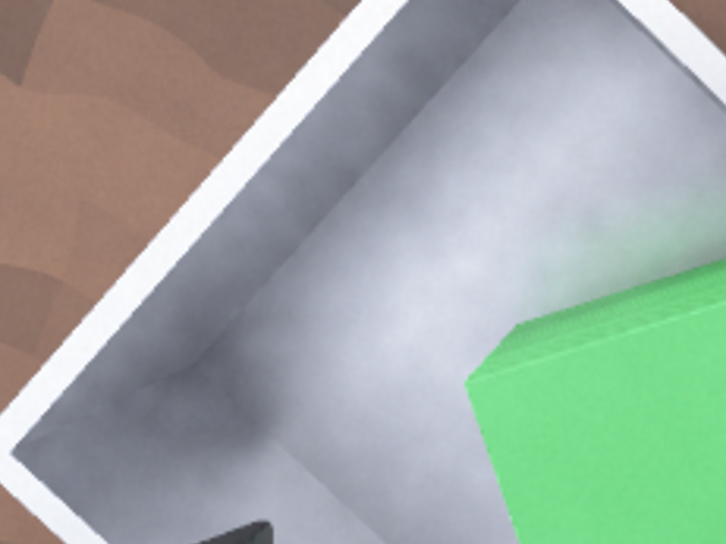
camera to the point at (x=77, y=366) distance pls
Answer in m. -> 0.205
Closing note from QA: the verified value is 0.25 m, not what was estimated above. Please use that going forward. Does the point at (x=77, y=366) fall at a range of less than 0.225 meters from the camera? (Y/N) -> N
